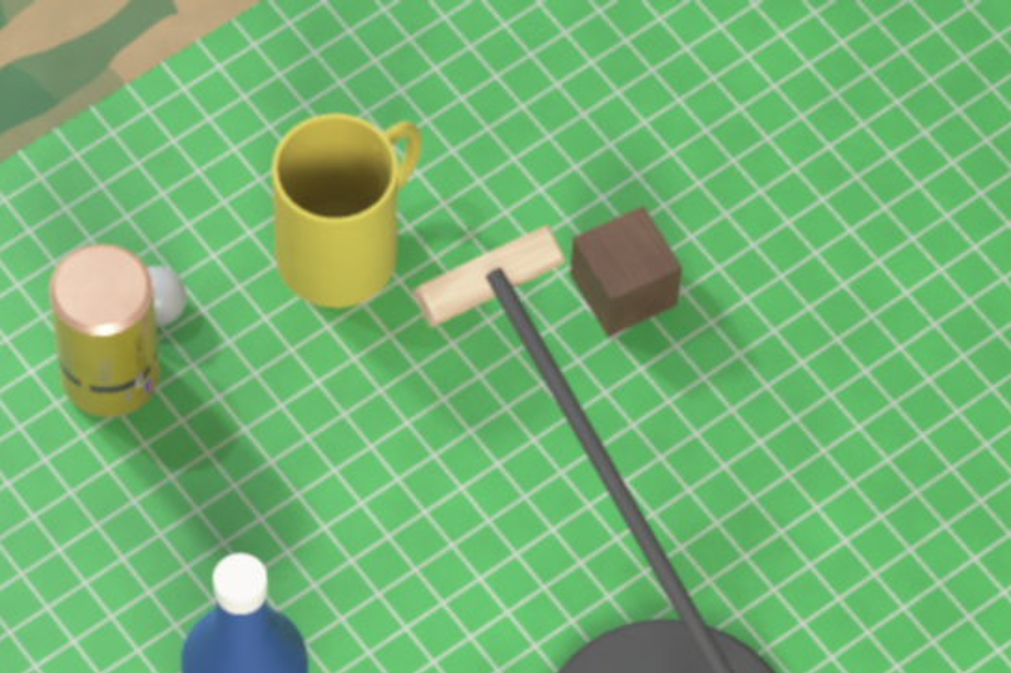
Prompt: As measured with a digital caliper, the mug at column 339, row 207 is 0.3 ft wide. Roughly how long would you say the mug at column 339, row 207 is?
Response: 0.5 ft

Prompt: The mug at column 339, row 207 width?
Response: 0.3 ft

